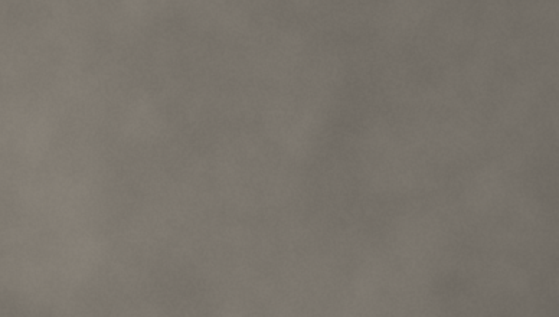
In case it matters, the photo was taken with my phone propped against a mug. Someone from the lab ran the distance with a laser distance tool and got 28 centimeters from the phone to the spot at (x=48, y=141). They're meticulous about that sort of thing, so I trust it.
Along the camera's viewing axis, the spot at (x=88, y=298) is 27.8 centimeters out.
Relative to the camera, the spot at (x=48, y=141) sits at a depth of 28 centimeters.
